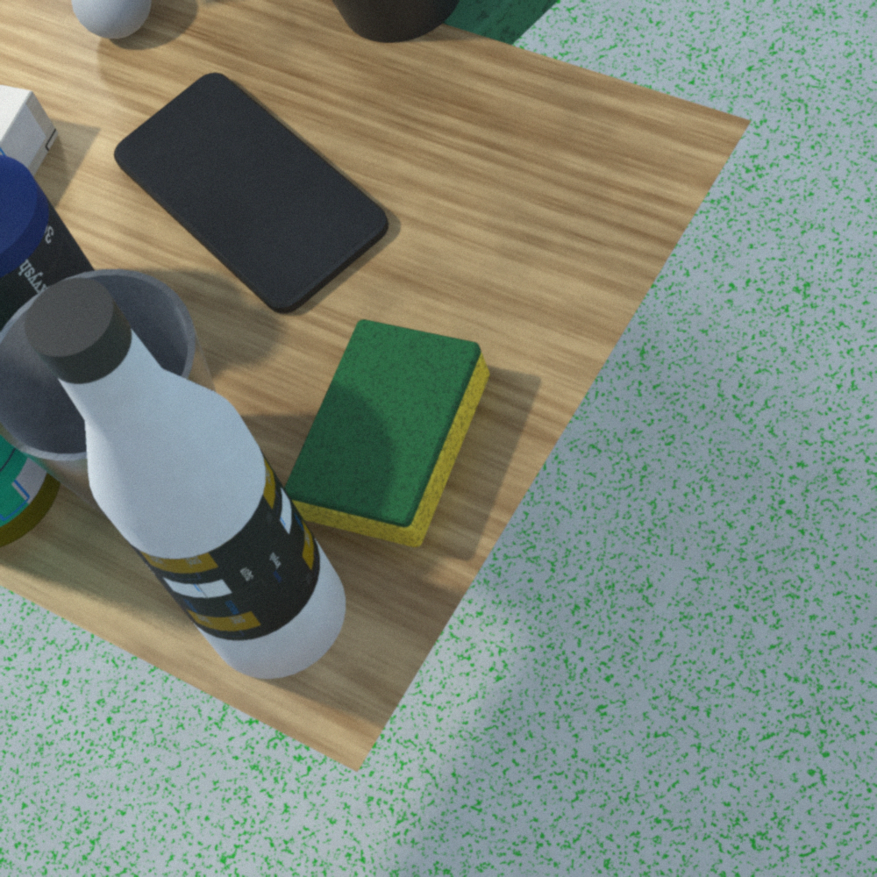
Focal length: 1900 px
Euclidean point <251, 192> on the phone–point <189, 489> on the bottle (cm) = 28.1
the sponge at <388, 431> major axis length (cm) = 9.3
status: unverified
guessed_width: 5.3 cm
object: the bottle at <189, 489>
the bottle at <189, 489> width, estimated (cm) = 5.8
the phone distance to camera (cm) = 90.7
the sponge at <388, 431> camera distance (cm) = 80.3
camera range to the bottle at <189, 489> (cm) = 66.1
